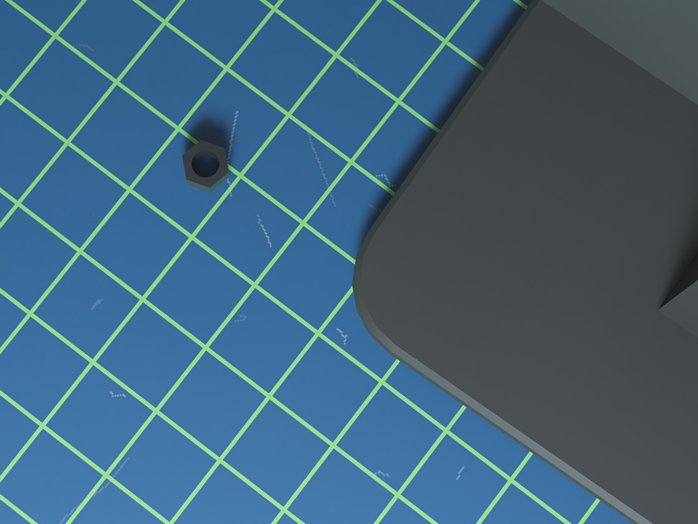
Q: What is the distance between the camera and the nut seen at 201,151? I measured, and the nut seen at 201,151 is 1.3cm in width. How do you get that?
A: Physical span ≈ 1.3 cm (your figure)
Edges: (185, 169), (227, 162)
Apparent span = √((227 - 185)² + (169 - 162)²) = 43 px
Focal length ≈ 1870 px
Distance from the camera = focal length × physical span / apparent span = 1870 × 1.3 / 43 = 56.5 cm
